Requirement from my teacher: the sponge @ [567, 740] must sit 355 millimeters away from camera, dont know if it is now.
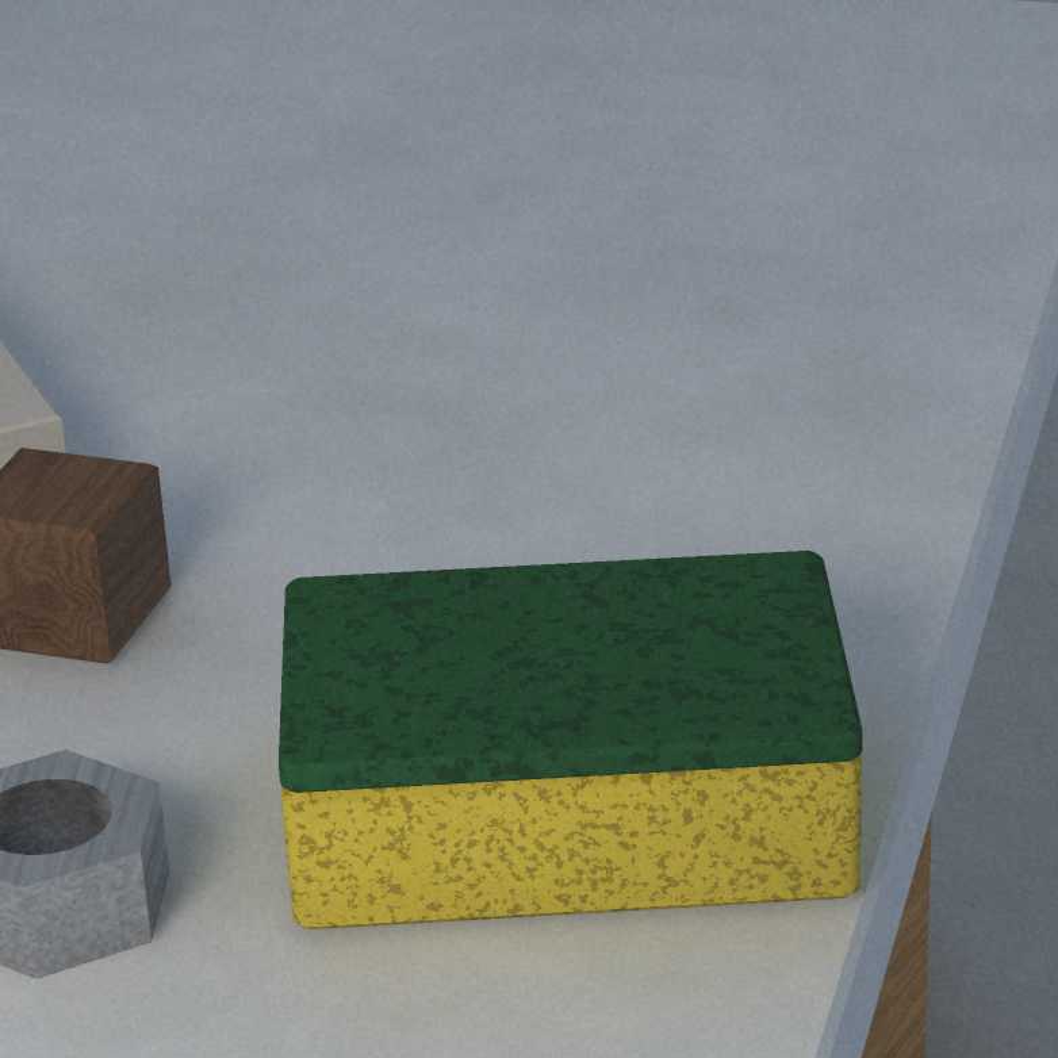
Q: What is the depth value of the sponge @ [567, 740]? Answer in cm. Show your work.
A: Actual size ≈ 10.4 cm
Edge pixels: (279, 754), (860, 723)
Size in the image = √((860 − 279)² + (754 − 723)²) = 582 px
Focal length ≈ 3400 px
Distance from the camera = focal length × actual size ÷ size in the image = 3400 × 10.4 ÷ 582 = 60.8 cm
